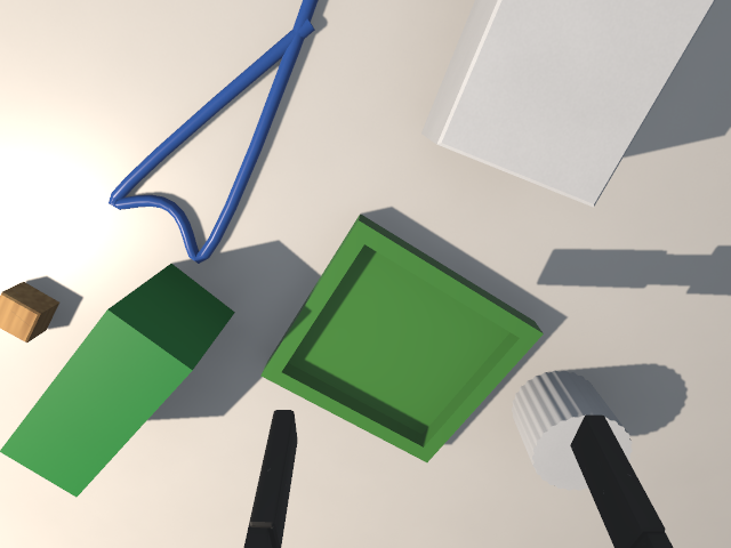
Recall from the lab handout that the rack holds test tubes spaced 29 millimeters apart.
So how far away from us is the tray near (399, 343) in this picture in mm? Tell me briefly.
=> About 199 millimeters.
